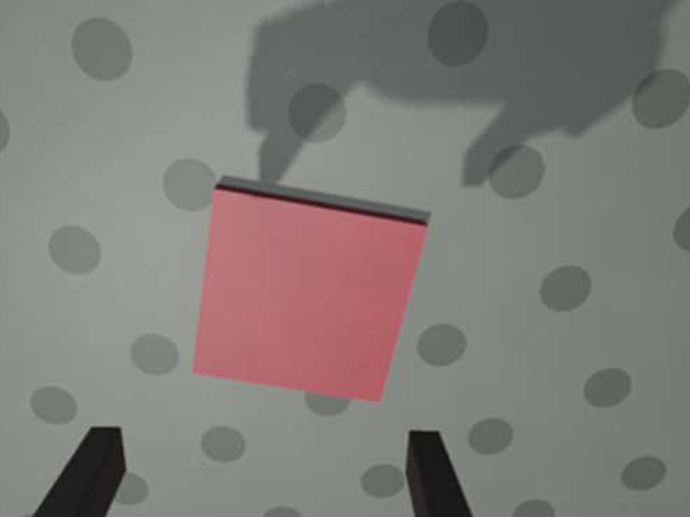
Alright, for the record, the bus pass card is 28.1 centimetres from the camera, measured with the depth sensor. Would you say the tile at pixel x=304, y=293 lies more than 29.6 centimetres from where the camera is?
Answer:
No.
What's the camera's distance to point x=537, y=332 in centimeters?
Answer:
24.4
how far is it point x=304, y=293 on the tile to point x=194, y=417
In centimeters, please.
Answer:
8.2
